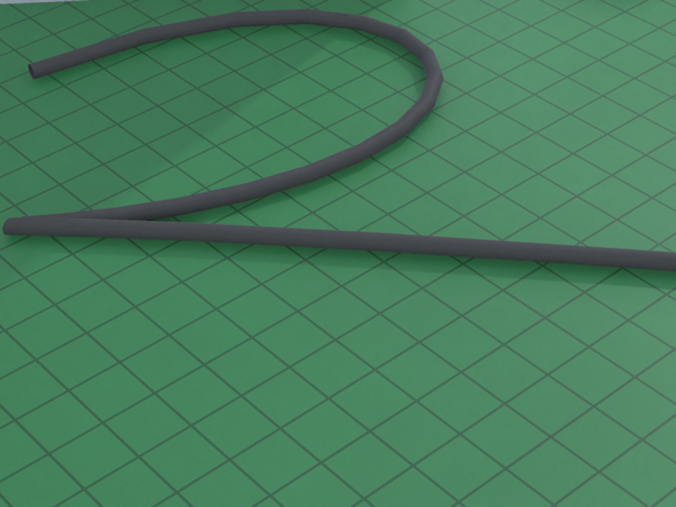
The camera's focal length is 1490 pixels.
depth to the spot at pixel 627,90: 39.1 cm
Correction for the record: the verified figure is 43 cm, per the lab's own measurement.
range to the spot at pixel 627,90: 43 cm
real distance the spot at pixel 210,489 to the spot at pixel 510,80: 17.6 cm
